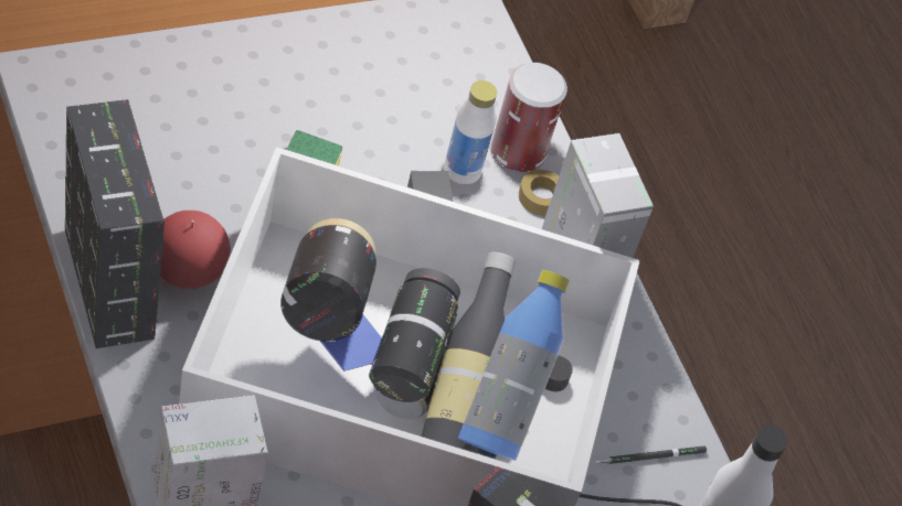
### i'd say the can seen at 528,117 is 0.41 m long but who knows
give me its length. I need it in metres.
0.13

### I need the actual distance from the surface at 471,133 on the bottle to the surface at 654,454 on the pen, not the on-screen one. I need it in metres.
0.41

